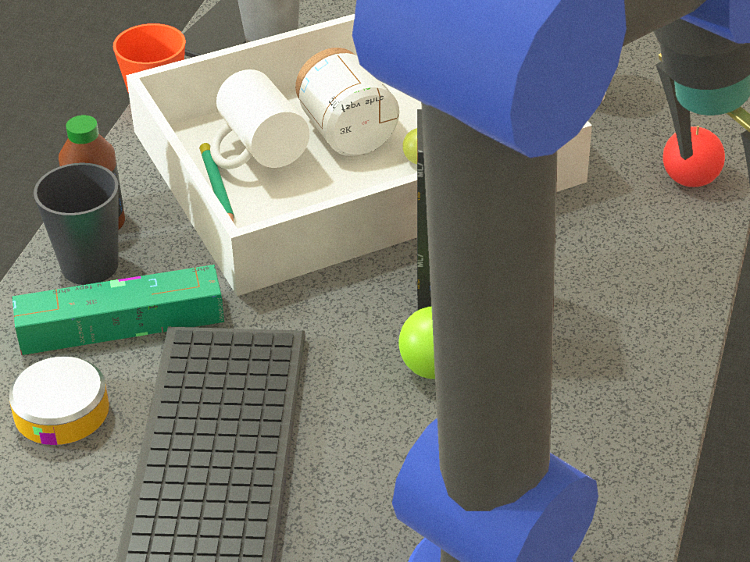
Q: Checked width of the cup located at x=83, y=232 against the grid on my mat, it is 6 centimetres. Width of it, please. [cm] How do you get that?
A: True size ≈ 6.0 cm (from the question)
No estimate is needed, so the answer is 6.0 cm.
